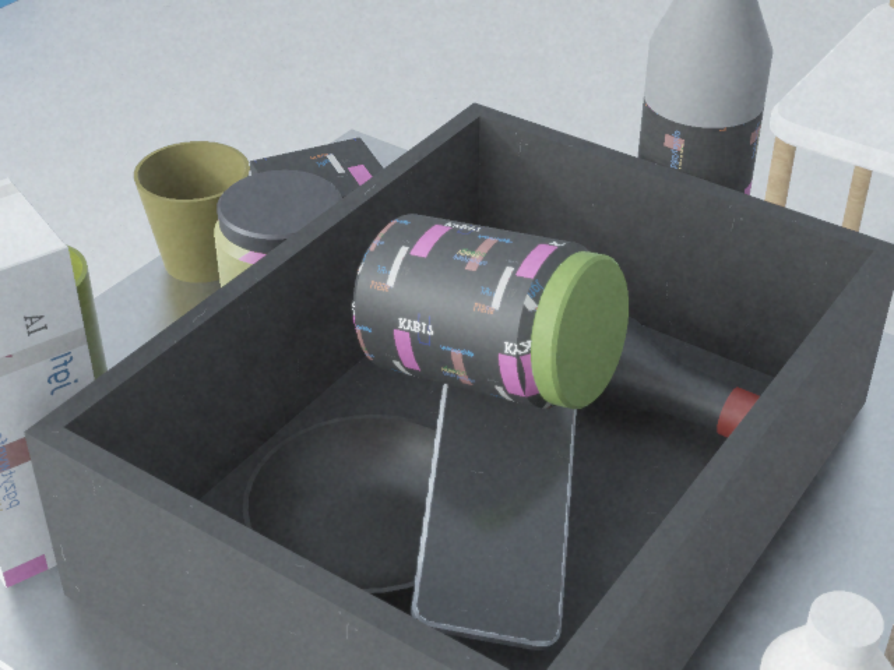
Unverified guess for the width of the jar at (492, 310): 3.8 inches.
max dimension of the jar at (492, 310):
5.8 inches
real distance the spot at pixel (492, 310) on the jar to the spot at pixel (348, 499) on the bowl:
6.5 inches
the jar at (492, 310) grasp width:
3.4 inches
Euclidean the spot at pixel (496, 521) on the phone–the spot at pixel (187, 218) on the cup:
13.1 inches
